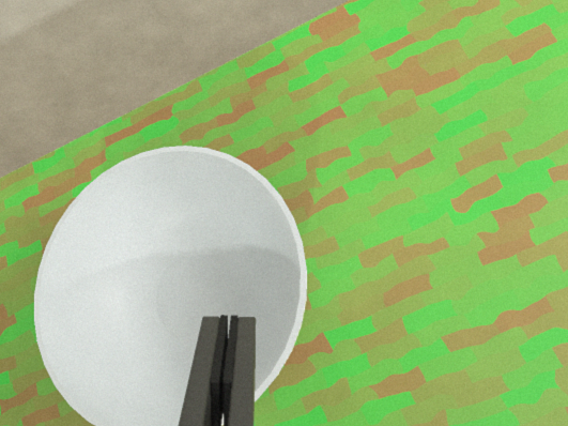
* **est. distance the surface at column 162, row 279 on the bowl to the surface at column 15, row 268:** 117 mm
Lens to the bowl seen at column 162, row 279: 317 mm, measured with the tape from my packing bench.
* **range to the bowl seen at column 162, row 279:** 317 mm
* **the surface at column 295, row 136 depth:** 329 mm
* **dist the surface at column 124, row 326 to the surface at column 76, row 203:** 81 mm
